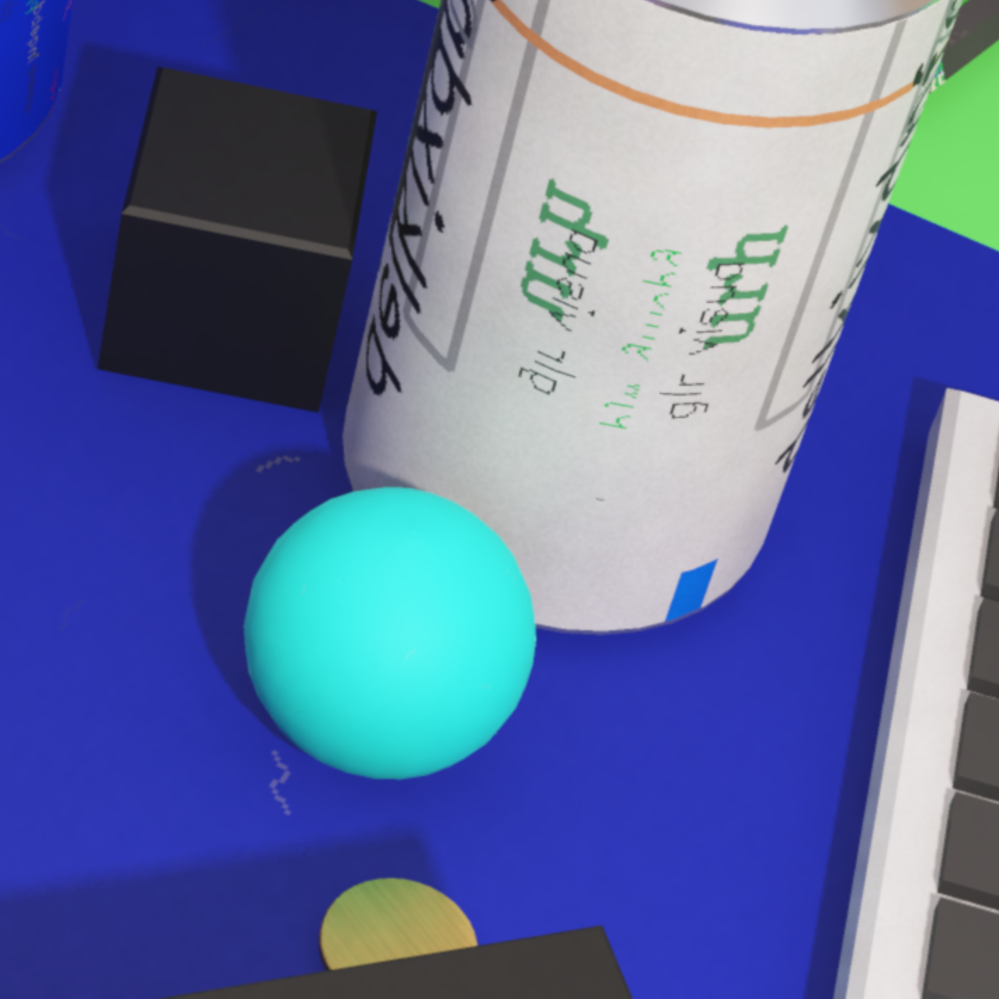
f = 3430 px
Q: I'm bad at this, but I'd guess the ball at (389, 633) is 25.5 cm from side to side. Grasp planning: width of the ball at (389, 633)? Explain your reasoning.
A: Distance from the camera ≈ 46.1 cm
Edges: (244, 632), (535, 632)
Size in the image = 535 − 244 = 291 px
Real size = distance from the camera × size in the image / focal length = 46.1 × 291 / 3430 = 3.9 cm
